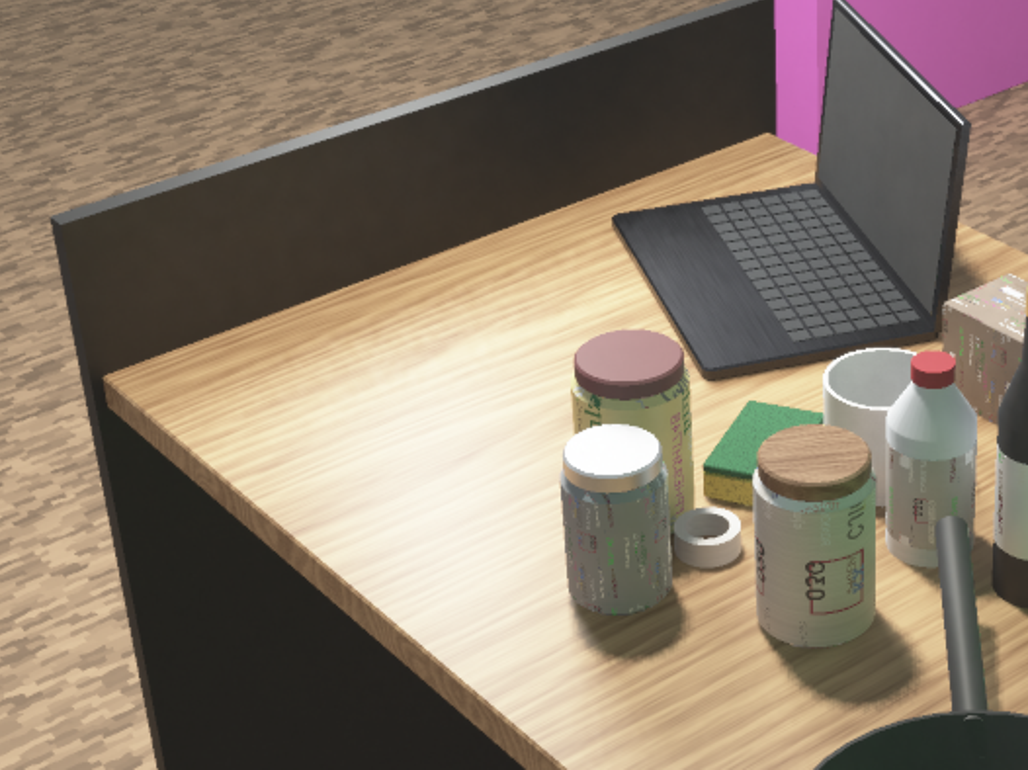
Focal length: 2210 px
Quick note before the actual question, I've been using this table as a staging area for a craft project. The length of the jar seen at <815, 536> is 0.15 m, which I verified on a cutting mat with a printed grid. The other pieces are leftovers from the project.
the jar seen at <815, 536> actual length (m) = 0.15
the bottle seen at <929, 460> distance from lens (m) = 1.54
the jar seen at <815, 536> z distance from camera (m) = 1.45
